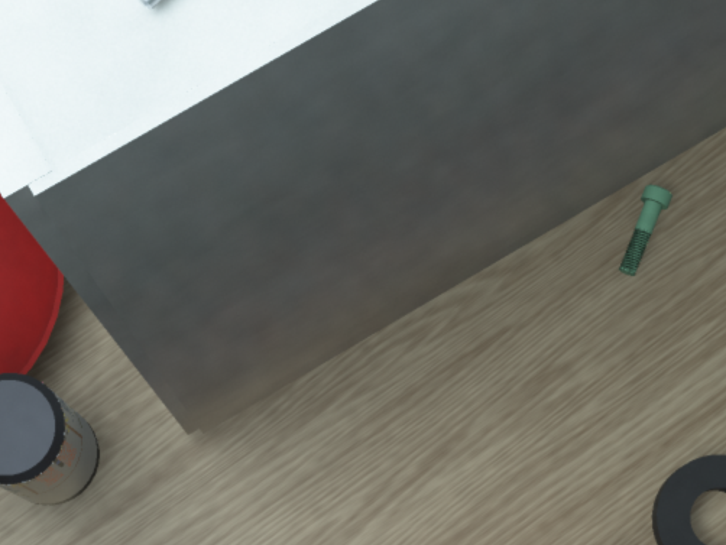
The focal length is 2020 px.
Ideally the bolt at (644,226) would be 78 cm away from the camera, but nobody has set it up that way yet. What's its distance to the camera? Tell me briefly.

108.8 cm, roughly.

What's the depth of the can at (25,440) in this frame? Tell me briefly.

94.4 cm, roughly.

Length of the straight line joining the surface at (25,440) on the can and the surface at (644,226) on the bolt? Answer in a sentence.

The distance is about 35.7 cm.

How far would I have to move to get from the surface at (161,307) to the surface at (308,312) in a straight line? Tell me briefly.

Roughly 18.8 cm in a straight line.

